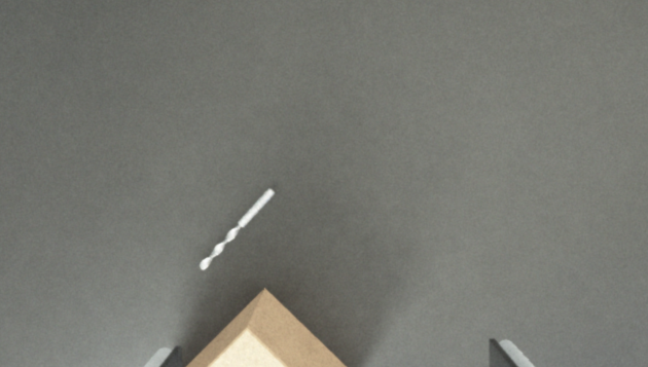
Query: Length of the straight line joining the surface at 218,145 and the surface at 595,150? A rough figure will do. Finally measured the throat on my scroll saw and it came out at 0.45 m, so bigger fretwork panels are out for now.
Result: As the crow flies, the surface at 218,145 to the surface at 595,150 is 0.22 m.
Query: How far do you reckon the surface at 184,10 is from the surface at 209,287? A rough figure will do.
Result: The 3D distance between the surface at 184,10 and the surface at 209,287 comes to 0.16 m.
